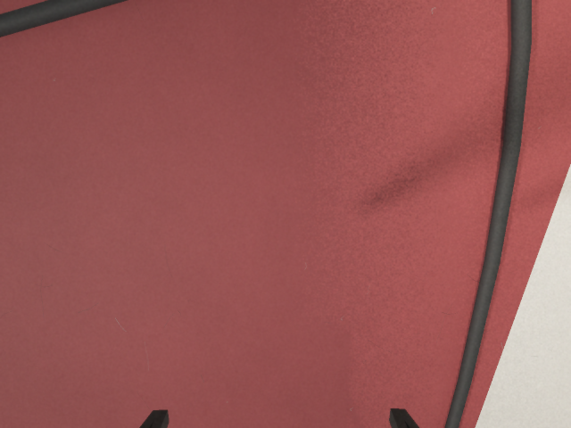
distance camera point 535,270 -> It's roughly 16 centimeters from the lens.
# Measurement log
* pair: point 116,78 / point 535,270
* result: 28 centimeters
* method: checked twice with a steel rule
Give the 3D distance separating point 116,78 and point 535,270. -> No need to estimate: it's 28 centimeters.
